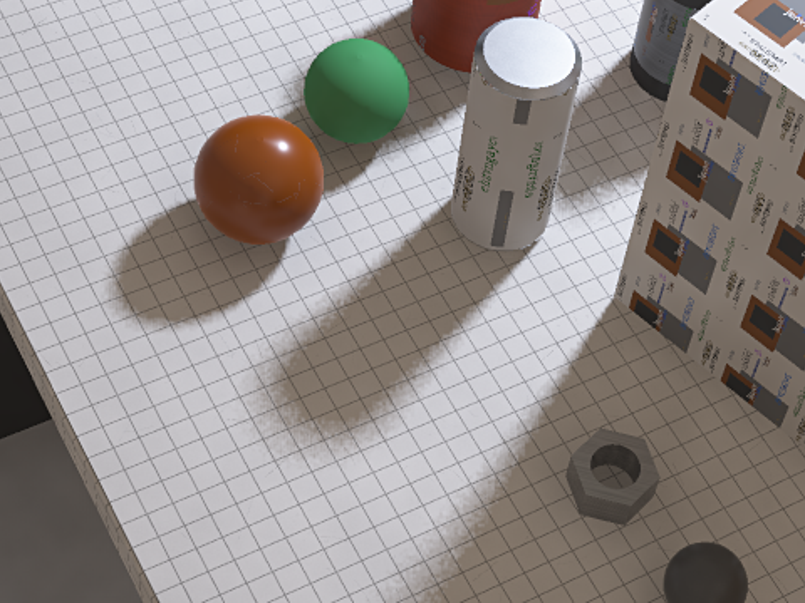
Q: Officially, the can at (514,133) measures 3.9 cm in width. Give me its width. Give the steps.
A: Real size ≈ 3.9 cm (from the question)
No estimate is needed, so the answer is 3.9 cm.
